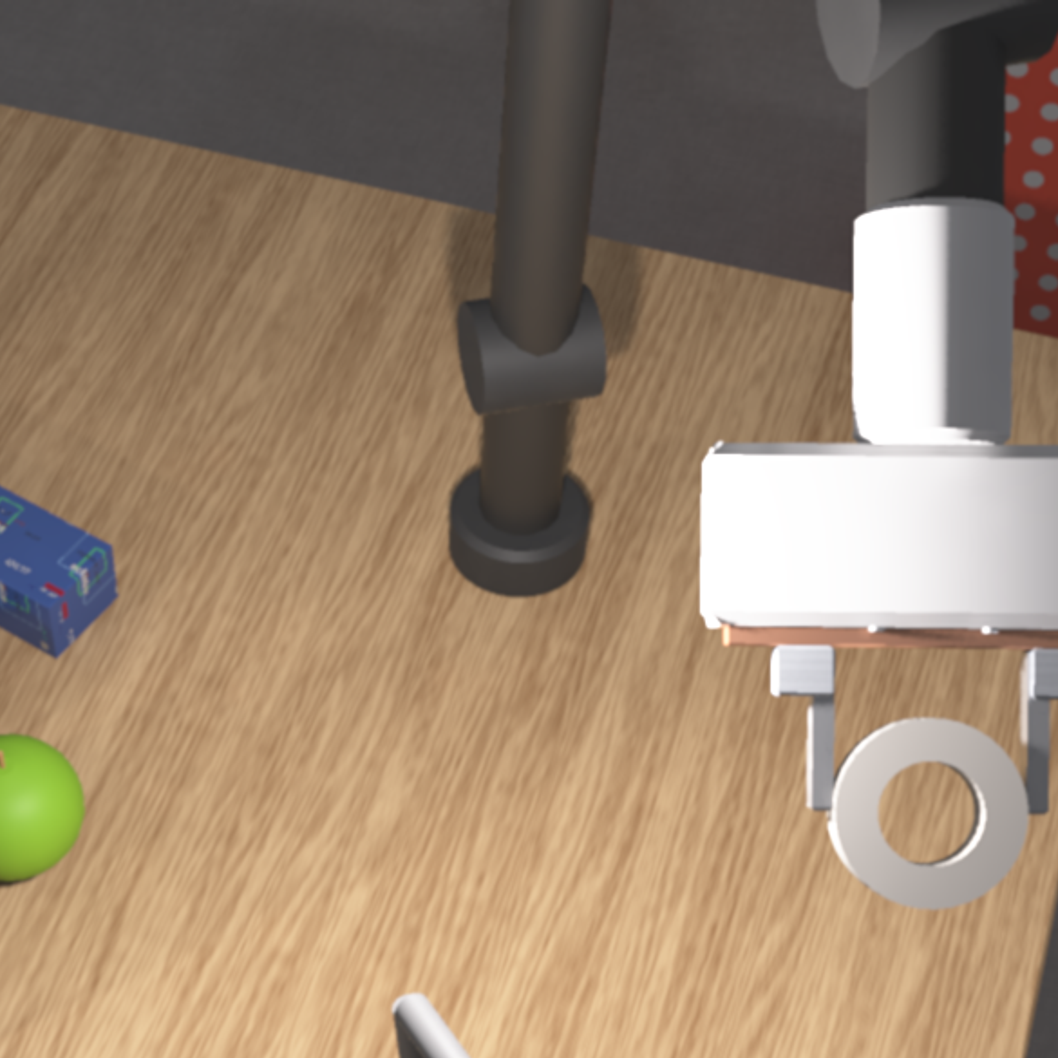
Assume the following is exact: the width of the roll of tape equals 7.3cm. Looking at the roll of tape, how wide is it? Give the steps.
True size = 7.3 cm (your figure)
There's nothing to calculate: the width is 7.3 cm.
